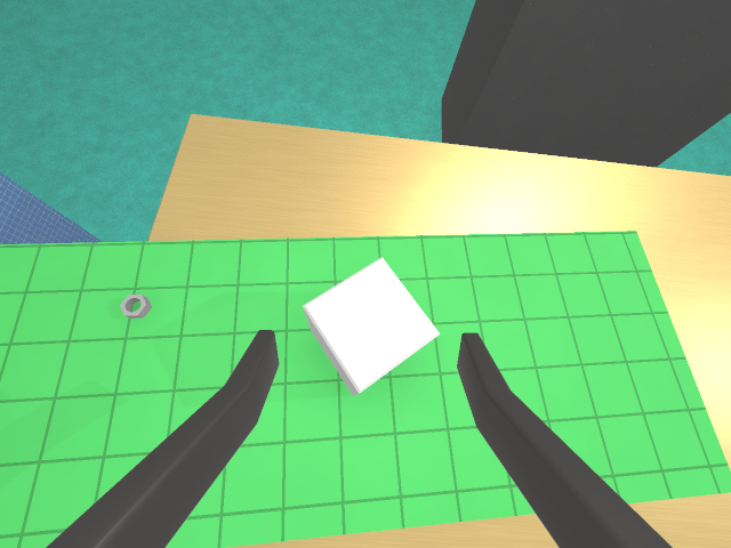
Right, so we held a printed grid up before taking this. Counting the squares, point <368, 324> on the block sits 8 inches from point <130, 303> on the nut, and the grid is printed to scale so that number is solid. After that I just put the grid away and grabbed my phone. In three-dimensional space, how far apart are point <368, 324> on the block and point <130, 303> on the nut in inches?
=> 8 inches.
